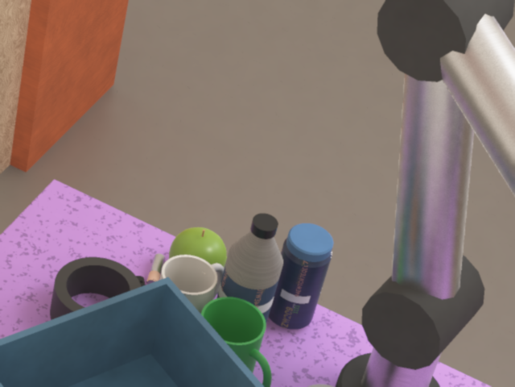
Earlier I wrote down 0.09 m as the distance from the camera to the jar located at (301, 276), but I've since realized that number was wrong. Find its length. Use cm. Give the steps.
Distance from the camera ≈ 200.5 cm
Edges: (287, 328), (313, 224)
Span in the image = sqrt((313 - 287)^2 + (328 - 224)^2) = 107 px
Focal length ≈ 1650 px
Real span = distance from the camera * span in the image / focal length = 200.5 * 107 / 1650 = 13.0 cm
